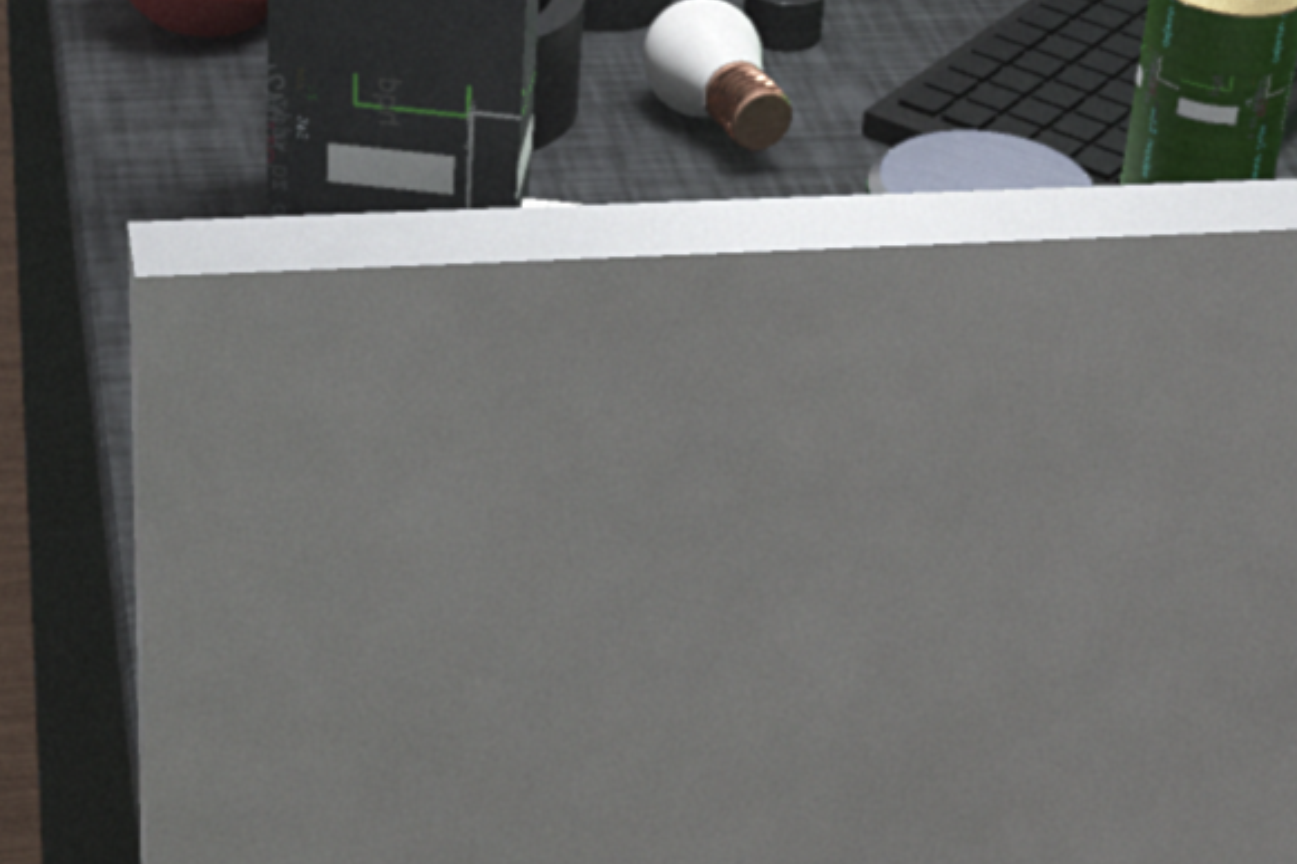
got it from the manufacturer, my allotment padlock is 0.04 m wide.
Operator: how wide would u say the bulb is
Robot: 0.04 m
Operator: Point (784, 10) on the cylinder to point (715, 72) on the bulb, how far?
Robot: 0.09 m
